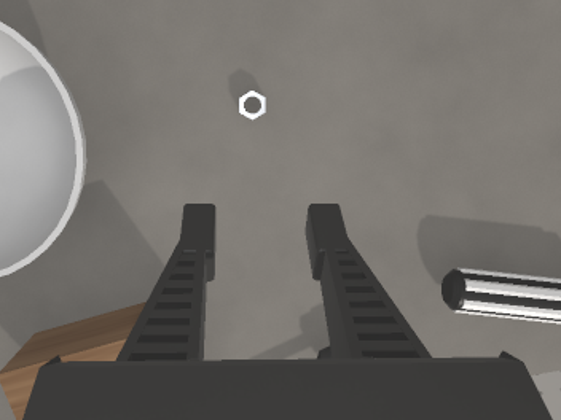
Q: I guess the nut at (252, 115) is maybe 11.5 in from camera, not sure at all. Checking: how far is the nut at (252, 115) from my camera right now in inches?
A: roughly 9.7 in
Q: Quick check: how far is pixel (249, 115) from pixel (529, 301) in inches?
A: roughly 6.7 in
